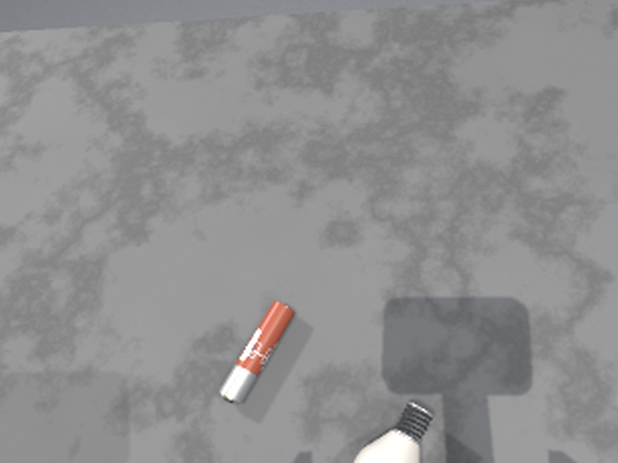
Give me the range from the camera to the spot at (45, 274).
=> 28.9 centimetres
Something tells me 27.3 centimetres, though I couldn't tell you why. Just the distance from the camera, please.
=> 28.9 centimetres
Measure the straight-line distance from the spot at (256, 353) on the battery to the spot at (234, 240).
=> 6.4 centimetres
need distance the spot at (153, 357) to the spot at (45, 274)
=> 7.7 centimetres
